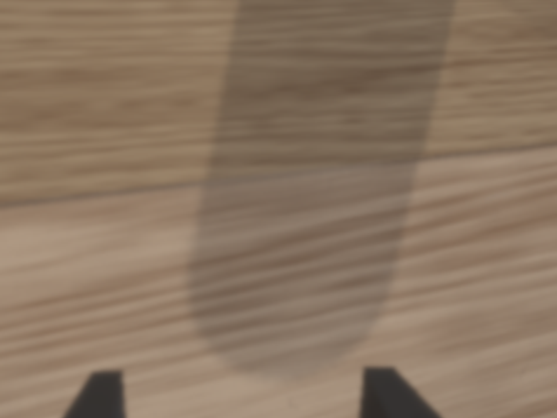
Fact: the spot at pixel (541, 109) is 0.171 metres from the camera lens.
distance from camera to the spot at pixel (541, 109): 0.171 metres
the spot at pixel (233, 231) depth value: 0.141 metres
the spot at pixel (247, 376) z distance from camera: 0.149 metres
